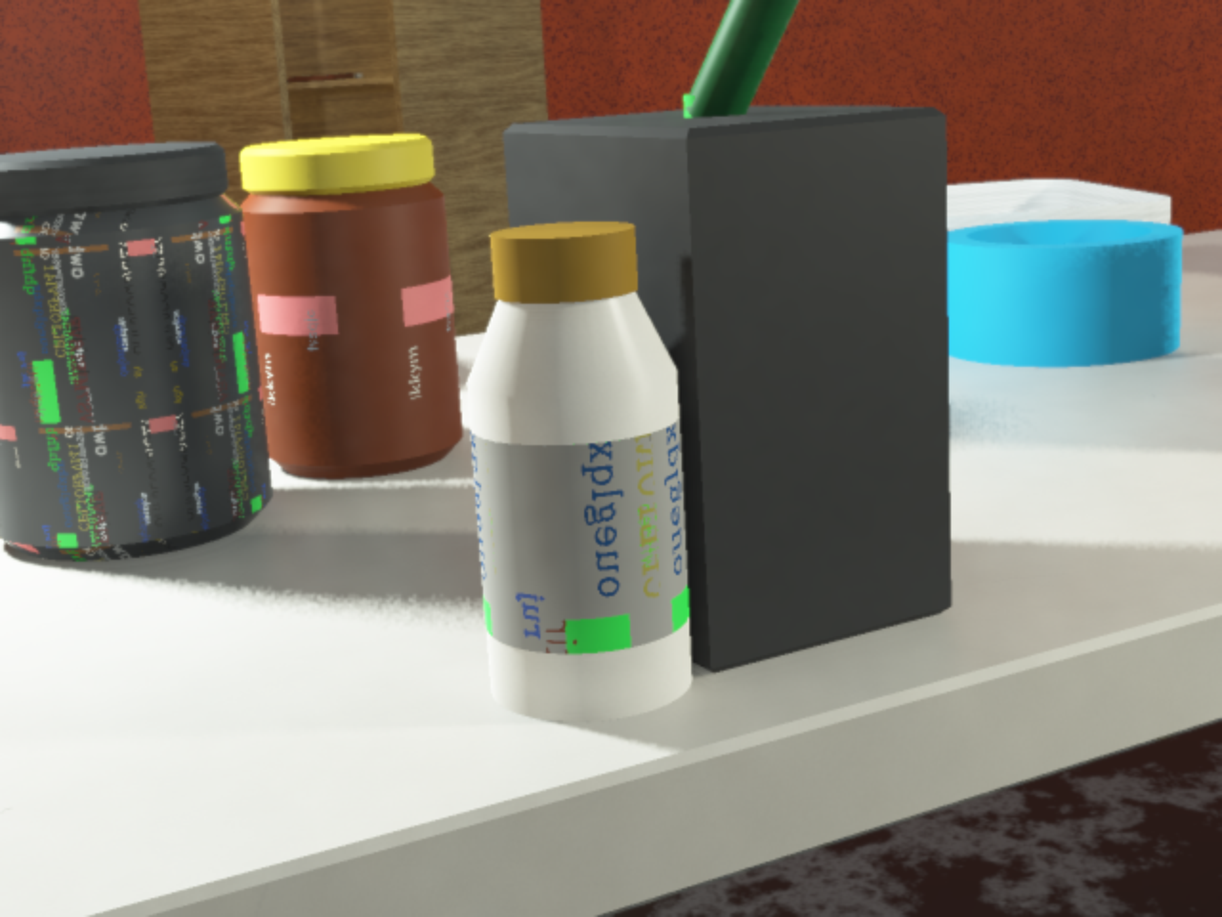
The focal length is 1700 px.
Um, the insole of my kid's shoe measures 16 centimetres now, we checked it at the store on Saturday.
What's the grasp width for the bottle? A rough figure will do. 4 centimetres.
